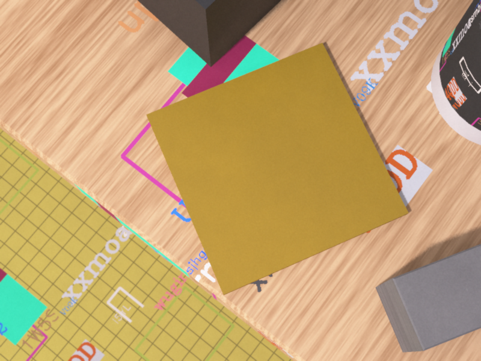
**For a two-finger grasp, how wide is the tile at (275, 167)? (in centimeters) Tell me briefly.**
It's about 9 cm across.

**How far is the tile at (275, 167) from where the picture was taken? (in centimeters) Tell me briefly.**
33 cm, roughly.

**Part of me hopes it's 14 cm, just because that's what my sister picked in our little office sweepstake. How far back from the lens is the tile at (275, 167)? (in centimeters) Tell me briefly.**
That's 33 cm.

